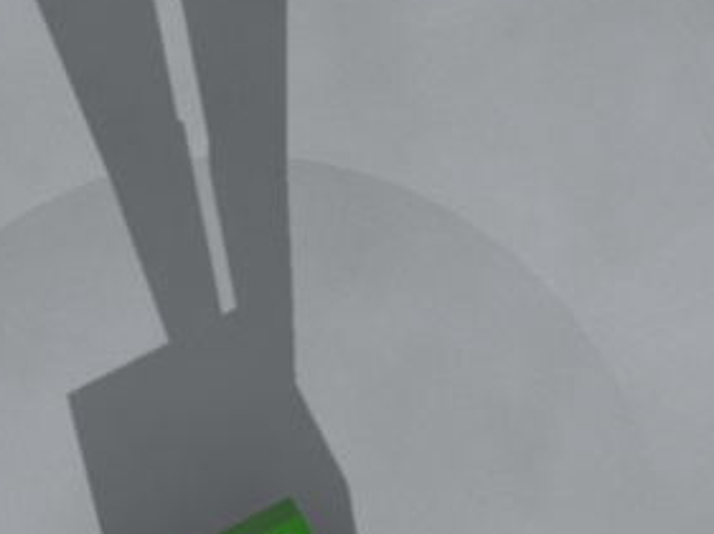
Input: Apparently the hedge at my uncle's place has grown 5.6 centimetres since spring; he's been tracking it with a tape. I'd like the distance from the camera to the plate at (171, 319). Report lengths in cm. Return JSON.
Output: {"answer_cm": 20.3}
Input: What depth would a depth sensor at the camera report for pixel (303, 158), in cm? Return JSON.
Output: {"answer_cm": 20.9}
